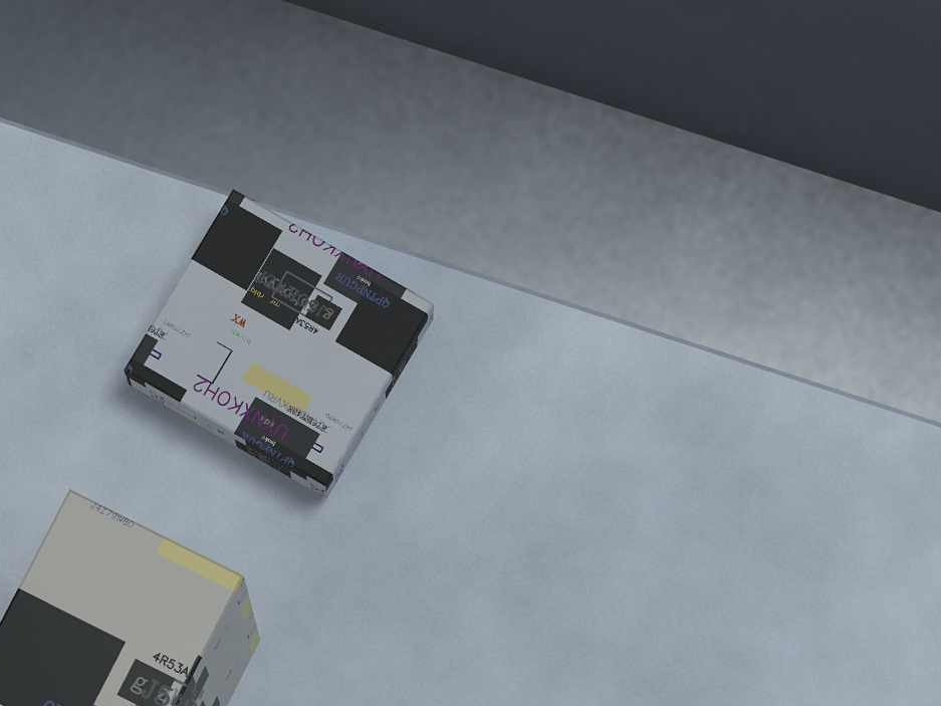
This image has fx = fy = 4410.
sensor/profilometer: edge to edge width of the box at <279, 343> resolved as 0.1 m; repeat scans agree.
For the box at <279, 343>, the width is 0.1 m.
